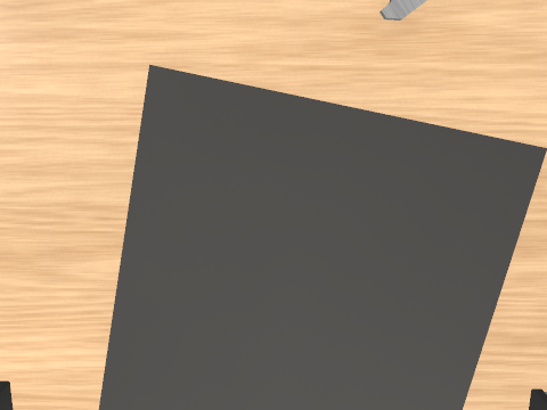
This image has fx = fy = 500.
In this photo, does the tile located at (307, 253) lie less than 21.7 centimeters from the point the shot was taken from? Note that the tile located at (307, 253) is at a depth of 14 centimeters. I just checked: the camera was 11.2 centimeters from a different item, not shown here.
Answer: Yes
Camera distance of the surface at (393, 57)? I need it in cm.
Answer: 13.2 centimeters
